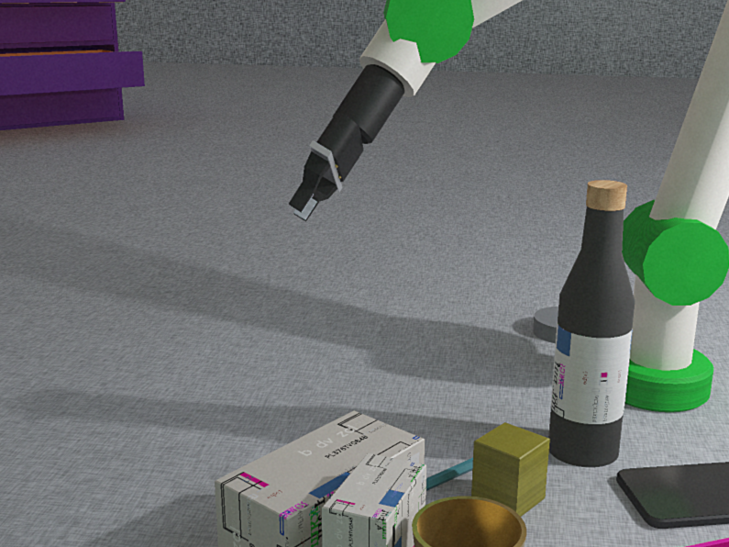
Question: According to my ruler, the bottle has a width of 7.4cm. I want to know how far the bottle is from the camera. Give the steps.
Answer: Physical size ~ 7.4 cm, as given
Edges: (558, 319), (631, 327)
Size in the image = sqrt((631 - 558)**2 + (327 - 319)**2) = 73 px
Focal length ~ 930 px
Depth = focal length * physical size / size in the image = 930 * 7.4 / 73 = 94.3 cm
